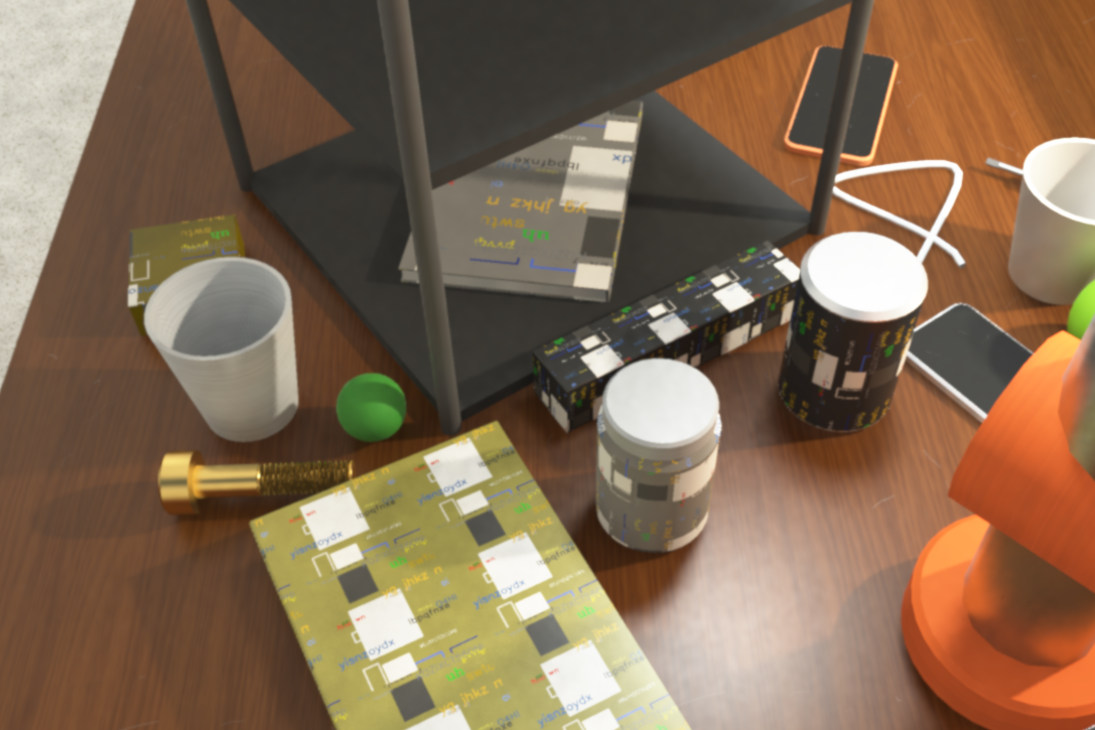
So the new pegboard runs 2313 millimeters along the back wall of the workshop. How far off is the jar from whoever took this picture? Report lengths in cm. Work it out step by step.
True span ≈ 6.4 cm
Opposite edges: (597, 450), (715, 460)
Span in pixels = √((715 − 597)² + (460 − 450)²) = 118 px
Focal length ≈ 1170 px
Depth = focal length × true span ÷ span in pixels = 1170 × 6.4 ÷ 118 = 63.5 cm
